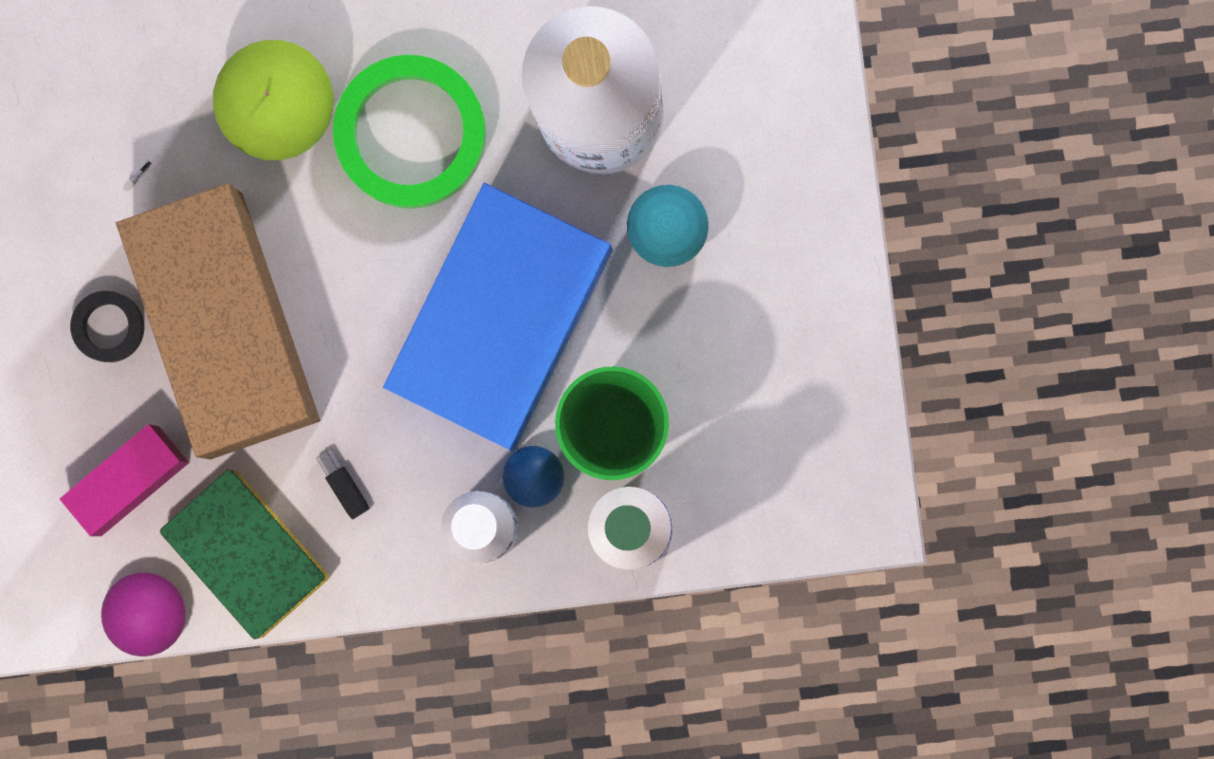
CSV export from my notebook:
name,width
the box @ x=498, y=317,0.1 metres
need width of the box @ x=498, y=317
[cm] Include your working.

True span ≈ 10.0 cm (your figure)
There's nothing to calculate: the width is 10.0 cm.
